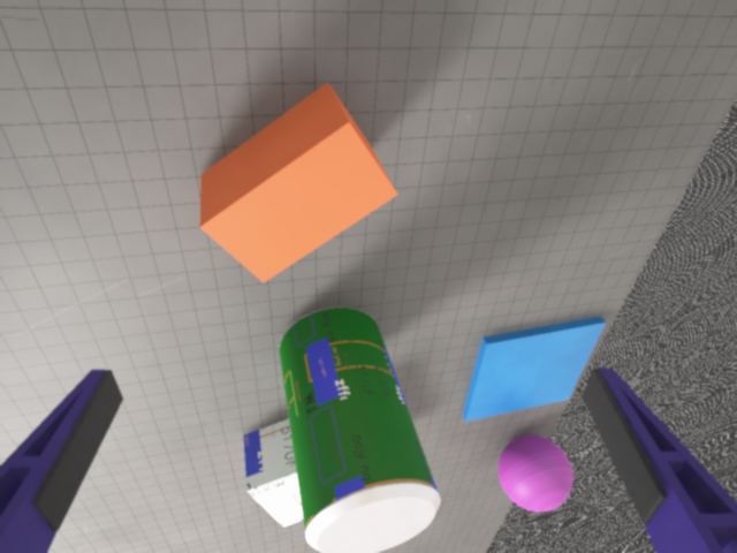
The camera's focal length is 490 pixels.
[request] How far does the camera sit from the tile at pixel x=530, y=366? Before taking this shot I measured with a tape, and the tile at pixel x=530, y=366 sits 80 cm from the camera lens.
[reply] 80 cm
